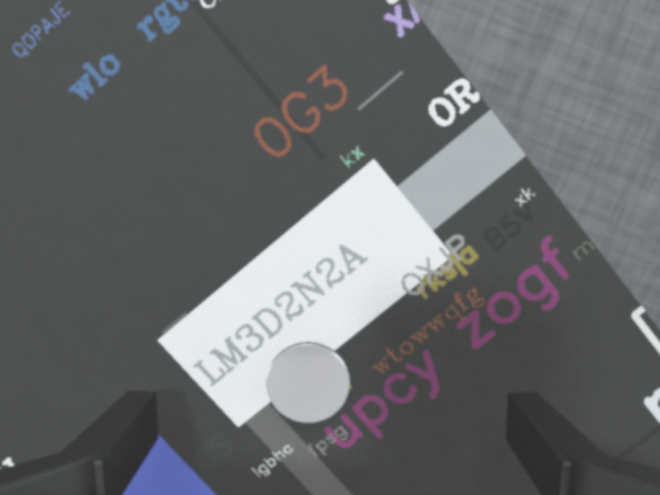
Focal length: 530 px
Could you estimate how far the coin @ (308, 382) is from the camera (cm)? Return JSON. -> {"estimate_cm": 11.5}
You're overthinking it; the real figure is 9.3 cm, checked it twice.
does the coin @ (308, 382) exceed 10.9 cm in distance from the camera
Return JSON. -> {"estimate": false}
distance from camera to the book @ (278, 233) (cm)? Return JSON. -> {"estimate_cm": 9}
